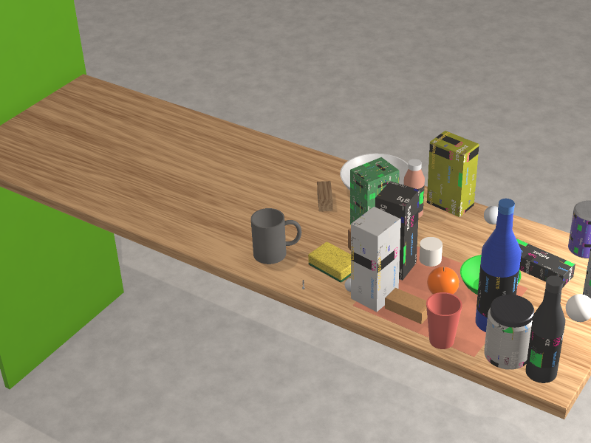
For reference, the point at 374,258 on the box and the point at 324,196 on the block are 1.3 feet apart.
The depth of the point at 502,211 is 6.5 feet.
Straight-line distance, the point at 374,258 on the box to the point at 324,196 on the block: 1.3 feet.
